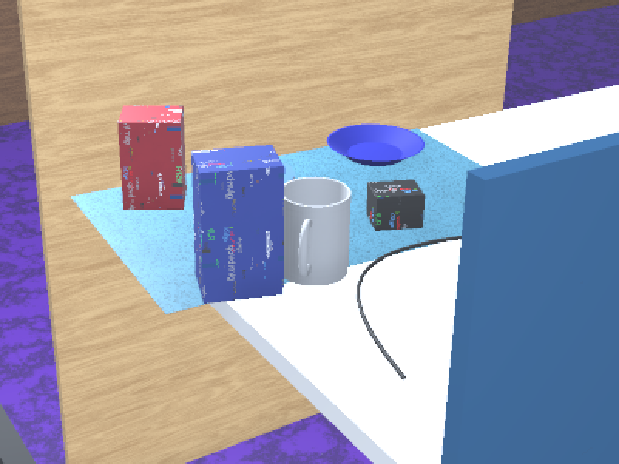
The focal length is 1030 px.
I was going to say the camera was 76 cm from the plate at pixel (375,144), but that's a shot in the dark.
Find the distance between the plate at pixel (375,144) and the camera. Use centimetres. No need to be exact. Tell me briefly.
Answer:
Close to 164 cm.
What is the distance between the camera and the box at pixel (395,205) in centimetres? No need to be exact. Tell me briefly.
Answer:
Around 136 cm.
